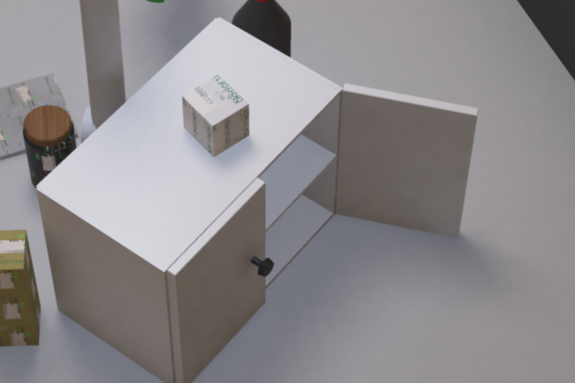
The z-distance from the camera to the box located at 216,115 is 2.25 metres.
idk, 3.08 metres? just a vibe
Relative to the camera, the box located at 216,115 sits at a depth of 2.25 metres.
